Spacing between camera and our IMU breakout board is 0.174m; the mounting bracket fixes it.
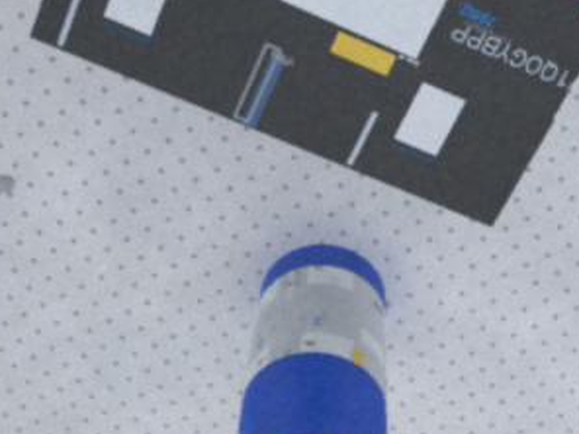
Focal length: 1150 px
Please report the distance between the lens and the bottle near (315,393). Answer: 0.349m.
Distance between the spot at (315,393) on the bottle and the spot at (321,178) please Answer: 0.088m.
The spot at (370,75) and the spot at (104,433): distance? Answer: 0.237m.
